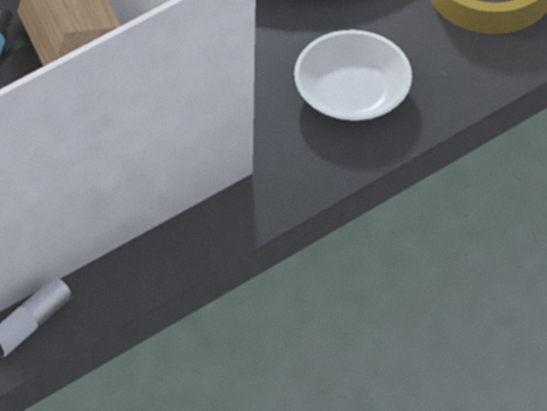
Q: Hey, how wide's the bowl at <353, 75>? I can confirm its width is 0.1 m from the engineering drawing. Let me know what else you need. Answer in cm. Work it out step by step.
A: Physical size = 10.0 cm (given)
No estimate is needed, so the answer is 10.0 cm.
